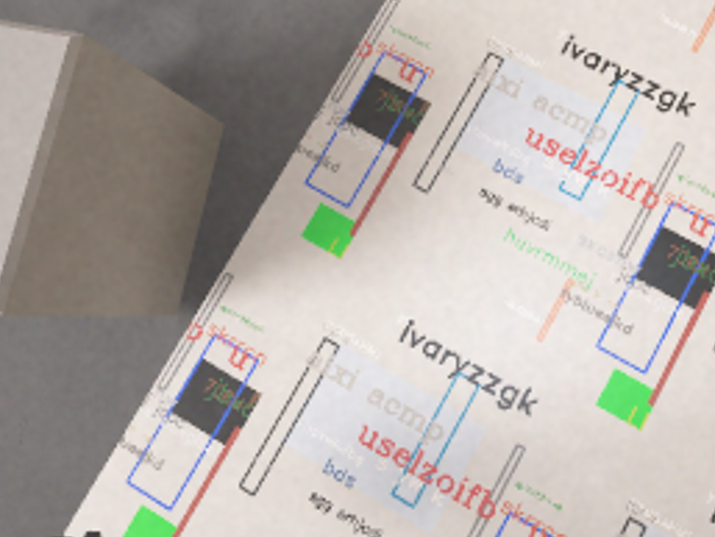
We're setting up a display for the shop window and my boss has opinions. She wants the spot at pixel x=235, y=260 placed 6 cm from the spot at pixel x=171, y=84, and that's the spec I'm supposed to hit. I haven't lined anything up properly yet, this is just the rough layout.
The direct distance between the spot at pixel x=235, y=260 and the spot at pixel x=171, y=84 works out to 4 cm.
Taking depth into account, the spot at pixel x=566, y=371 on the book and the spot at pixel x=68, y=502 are 10 cm apart.
